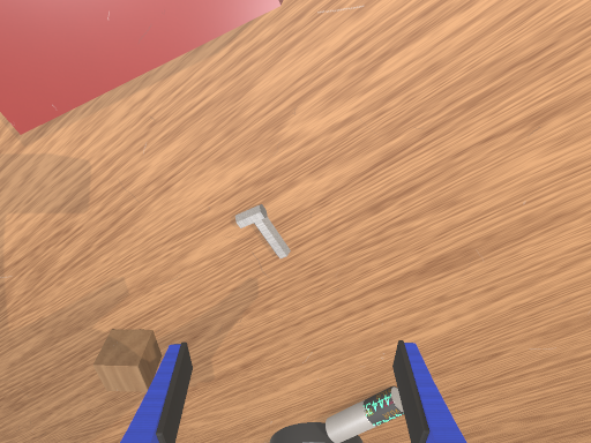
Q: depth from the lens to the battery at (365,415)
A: 0.308m
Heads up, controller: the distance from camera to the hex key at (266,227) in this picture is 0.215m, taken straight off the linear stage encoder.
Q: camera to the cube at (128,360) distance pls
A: 0.262m
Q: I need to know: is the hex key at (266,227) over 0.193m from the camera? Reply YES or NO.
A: YES
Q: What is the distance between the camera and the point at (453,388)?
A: 0.311m
